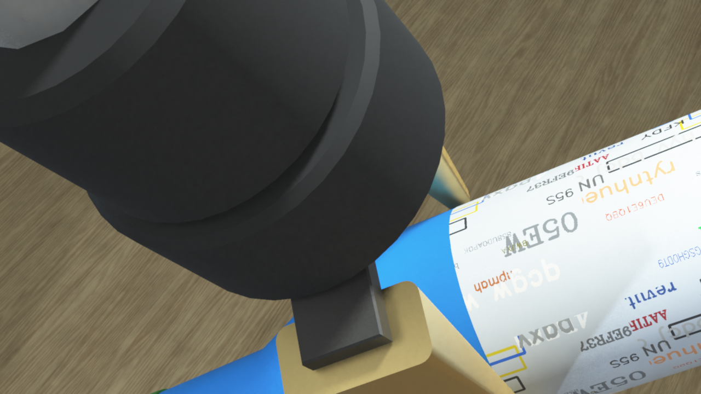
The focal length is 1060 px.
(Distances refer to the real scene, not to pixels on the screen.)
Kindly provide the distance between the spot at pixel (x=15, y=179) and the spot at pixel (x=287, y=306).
0.633m
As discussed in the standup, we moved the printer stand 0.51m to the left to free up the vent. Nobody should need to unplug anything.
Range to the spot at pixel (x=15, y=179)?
2.054m
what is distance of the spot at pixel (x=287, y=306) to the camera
1.814m
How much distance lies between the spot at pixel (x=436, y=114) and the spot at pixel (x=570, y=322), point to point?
0.116m
